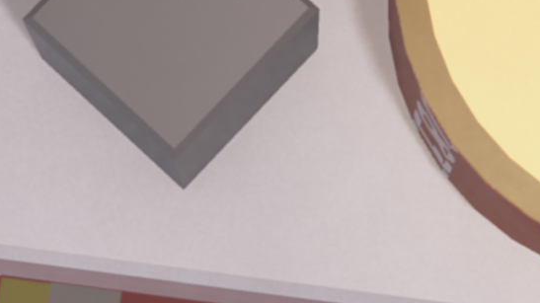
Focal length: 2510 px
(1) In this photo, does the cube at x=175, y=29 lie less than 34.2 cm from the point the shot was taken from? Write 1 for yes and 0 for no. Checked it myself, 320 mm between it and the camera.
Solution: 1
